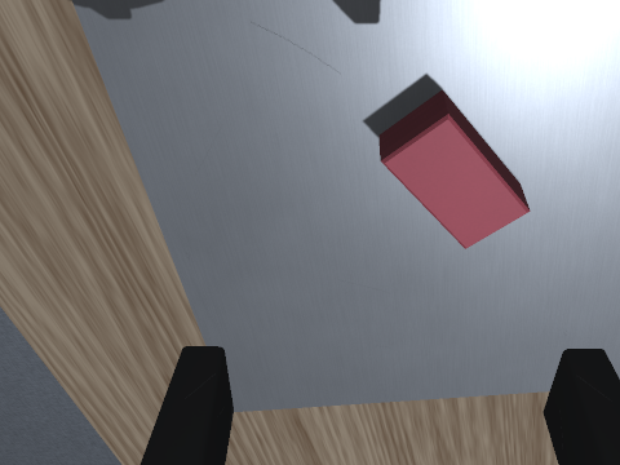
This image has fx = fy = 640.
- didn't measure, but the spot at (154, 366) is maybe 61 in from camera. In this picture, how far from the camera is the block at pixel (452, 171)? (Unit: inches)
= 7.9
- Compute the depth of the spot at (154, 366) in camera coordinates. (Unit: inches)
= 11.8
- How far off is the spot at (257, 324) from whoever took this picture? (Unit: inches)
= 10.9
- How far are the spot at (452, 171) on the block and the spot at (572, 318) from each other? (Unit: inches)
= 4.3
